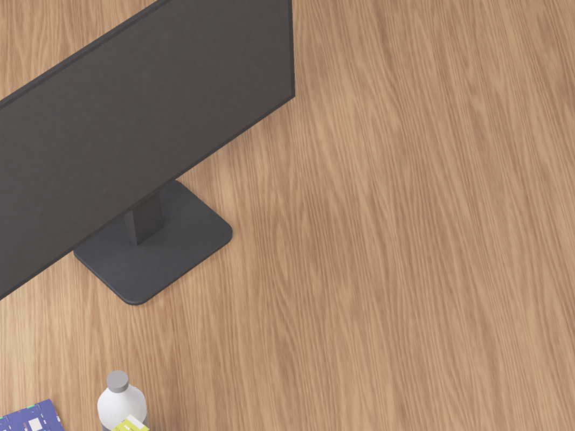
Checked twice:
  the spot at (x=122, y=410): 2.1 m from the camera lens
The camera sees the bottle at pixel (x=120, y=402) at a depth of 2.1 m.
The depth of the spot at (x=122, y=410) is 2.1 m.
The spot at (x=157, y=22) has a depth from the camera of 2.1 m.
